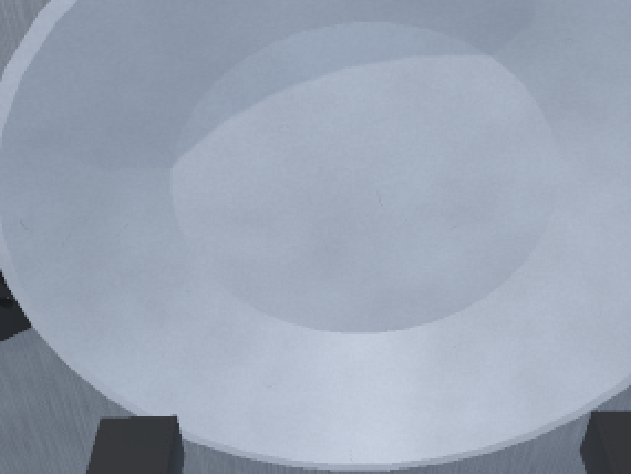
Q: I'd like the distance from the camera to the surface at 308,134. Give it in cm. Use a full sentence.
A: In camera coordinates, the surface at 308,134 has a depth of 17 cm.
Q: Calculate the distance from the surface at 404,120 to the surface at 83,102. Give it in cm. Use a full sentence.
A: Between the surface at 404,120 and the surface at 83,102, the distance is 6.6 cm.
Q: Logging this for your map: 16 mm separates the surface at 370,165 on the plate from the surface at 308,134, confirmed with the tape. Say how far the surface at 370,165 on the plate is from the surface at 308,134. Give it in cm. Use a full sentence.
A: Measured point to point, the surface at 370,165 on the plate and the surface at 308,134 are 1.6 cm apart.
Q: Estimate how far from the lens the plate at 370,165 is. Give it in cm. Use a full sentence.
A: In camera coordinates, the plate at 370,165 has a depth of 17.5 cm.
